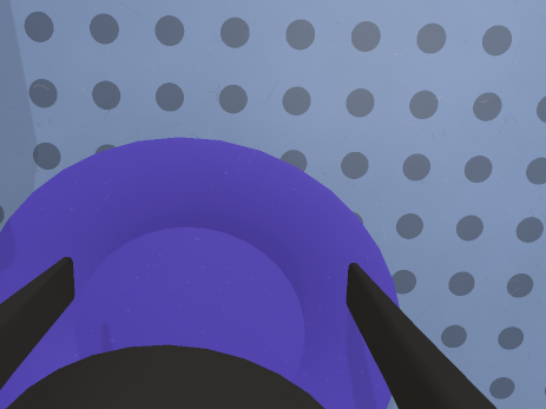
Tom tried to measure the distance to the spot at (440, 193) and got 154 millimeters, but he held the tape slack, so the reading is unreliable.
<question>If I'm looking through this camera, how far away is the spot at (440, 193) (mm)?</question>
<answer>The camera is 186 millimeters from the spot at (440, 193).</answer>
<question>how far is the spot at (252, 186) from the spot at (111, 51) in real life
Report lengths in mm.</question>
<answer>78 millimeters</answer>
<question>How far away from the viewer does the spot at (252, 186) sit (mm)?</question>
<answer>167 millimeters or so.</answer>
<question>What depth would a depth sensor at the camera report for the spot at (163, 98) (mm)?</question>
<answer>Looks like 167 millimeters.</answer>
